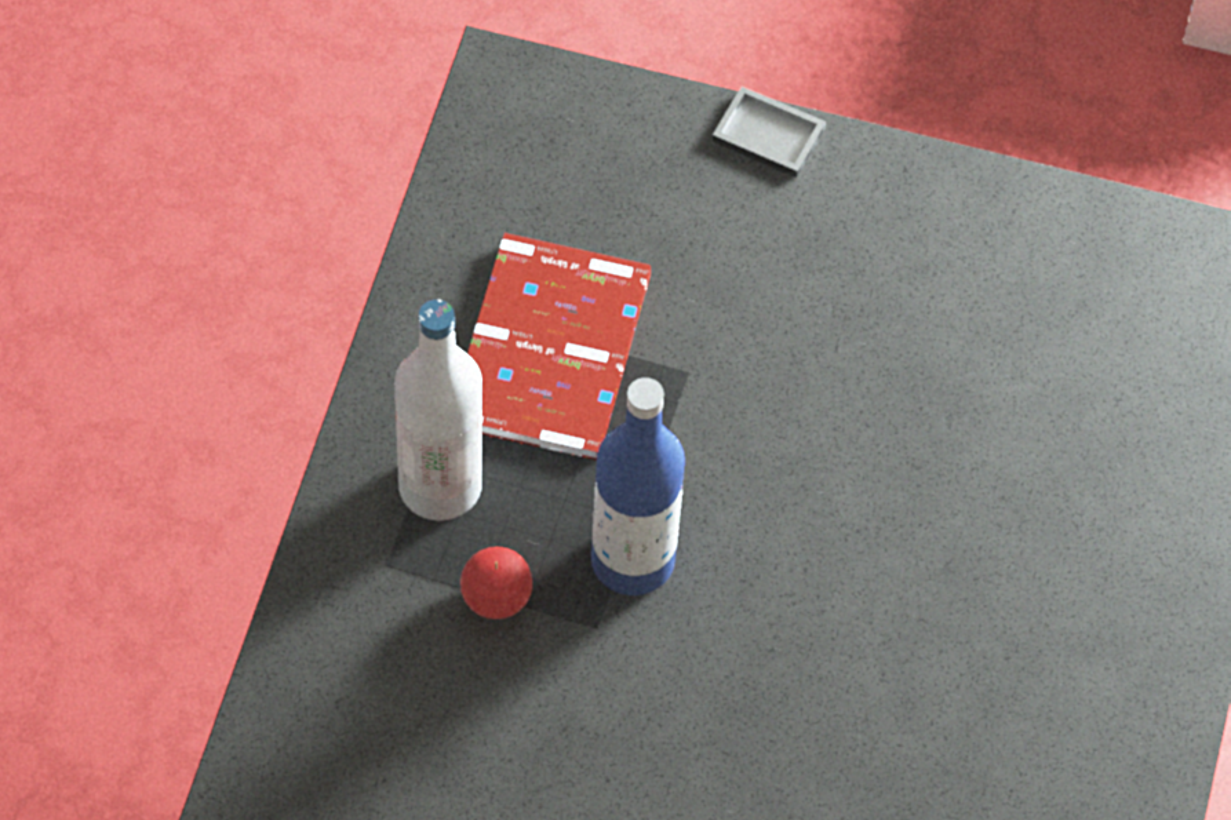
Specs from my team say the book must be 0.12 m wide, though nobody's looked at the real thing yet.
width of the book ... 0.14 m.
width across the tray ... 0.09 m.
